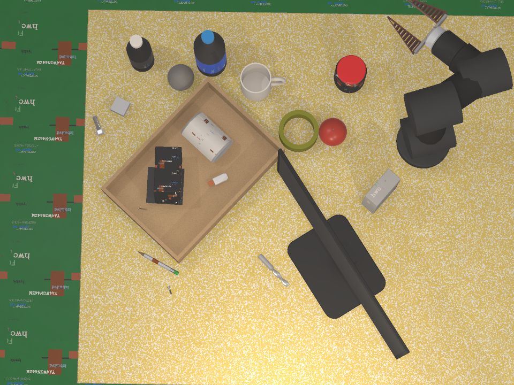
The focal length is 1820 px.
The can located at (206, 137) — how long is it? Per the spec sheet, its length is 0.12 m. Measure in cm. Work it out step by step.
True span = 12.0 cm (given)
There's nothing to calculate: the length is 12.0 cm.
